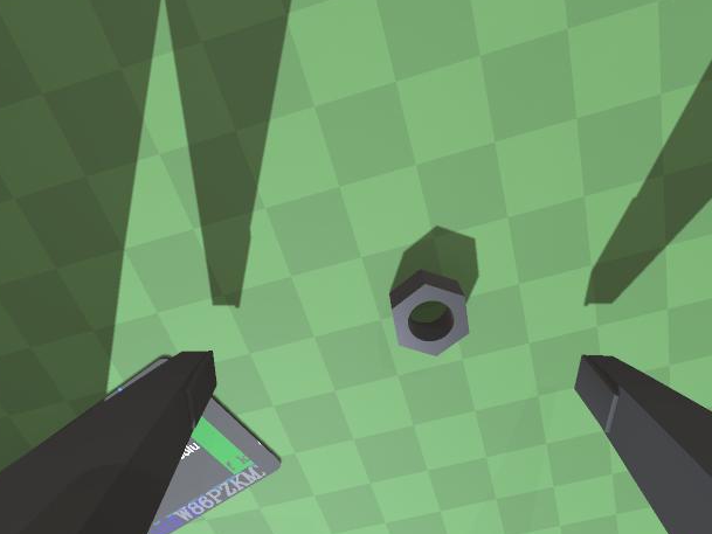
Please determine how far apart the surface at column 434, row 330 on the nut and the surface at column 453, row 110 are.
Around 58 millimeters
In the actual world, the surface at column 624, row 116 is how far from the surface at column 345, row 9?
Around 71 millimeters
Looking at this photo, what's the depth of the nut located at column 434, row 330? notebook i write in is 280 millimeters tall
Around 126 millimeters
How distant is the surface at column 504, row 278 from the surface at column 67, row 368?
Around 131 millimeters
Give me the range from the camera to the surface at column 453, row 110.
Around 109 millimeters
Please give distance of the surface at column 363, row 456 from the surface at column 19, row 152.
Around 130 millimeters
